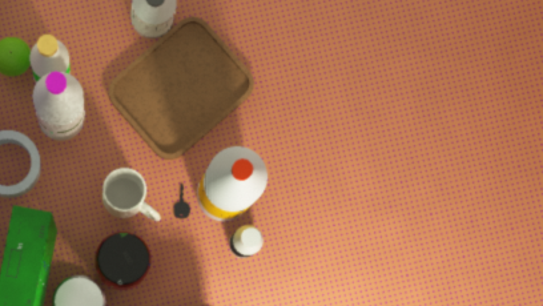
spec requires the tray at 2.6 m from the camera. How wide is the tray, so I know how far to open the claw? Roughly 0.2 m.
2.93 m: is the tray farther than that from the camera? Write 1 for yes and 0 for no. 0
